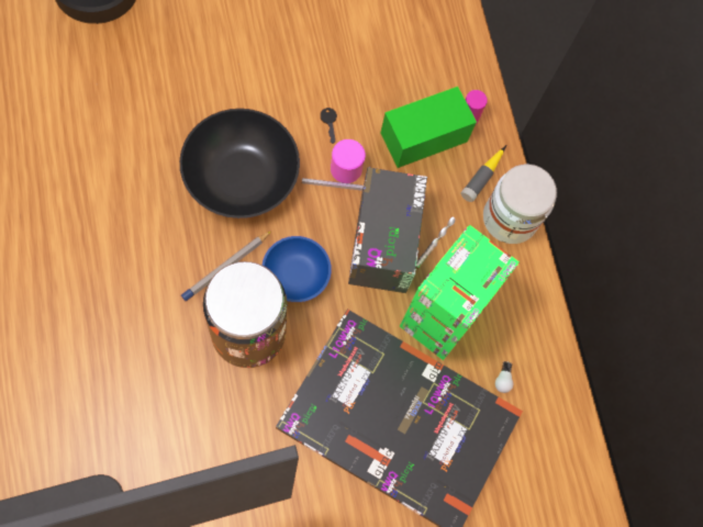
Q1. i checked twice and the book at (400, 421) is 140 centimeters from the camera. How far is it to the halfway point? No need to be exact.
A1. 70 centimeters

